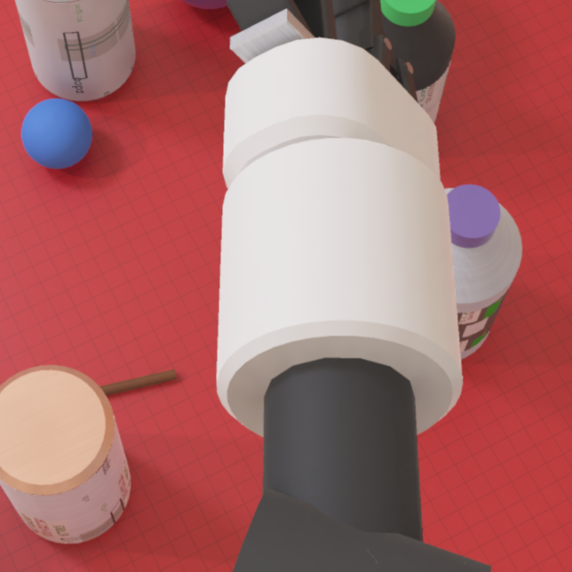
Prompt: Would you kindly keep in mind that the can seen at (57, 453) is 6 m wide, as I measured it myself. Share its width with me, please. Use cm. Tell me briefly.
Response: I think there's been a mix-up: it looks like 6 cm, not 6 m.

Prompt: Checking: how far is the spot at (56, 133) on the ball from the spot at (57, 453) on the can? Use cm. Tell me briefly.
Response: They're about 23 cm apart.

